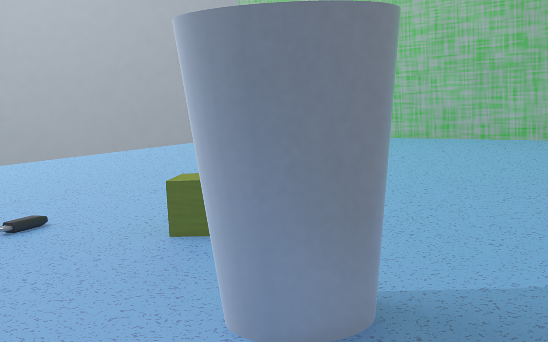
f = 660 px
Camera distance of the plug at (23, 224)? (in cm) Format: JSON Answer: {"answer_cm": 40.6}
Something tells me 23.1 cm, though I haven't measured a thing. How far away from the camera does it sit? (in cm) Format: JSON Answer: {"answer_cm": 40.6}
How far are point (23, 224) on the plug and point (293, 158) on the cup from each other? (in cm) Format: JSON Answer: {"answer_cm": 27}
